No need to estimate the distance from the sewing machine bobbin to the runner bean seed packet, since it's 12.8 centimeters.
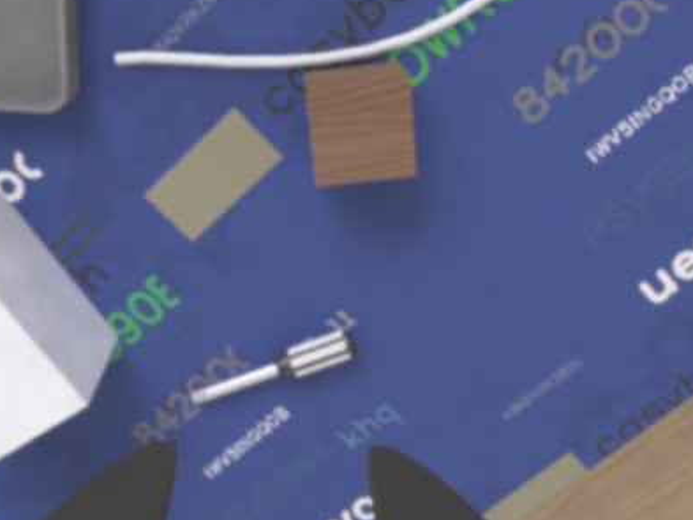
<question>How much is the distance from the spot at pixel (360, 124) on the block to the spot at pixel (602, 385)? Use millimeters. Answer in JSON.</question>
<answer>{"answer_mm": 235}</answer>
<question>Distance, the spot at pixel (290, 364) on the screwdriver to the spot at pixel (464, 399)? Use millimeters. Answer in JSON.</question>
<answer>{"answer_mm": 113}</answer>
